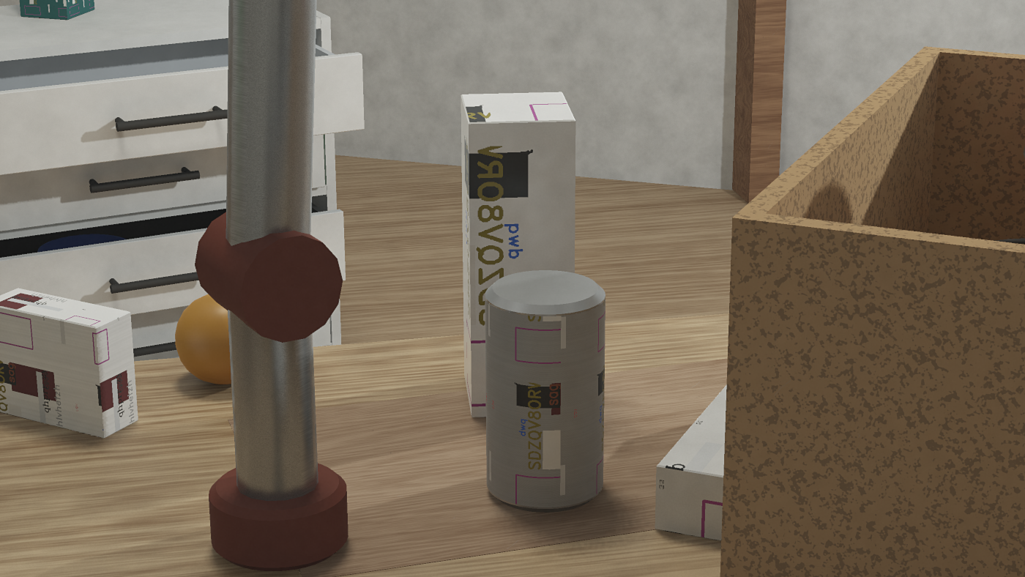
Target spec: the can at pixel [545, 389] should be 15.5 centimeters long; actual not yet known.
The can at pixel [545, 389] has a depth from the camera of 108.8 centimeters.
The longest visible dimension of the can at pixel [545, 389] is 13.3 centimeters.
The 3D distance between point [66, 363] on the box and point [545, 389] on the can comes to 31.2 centimeters.
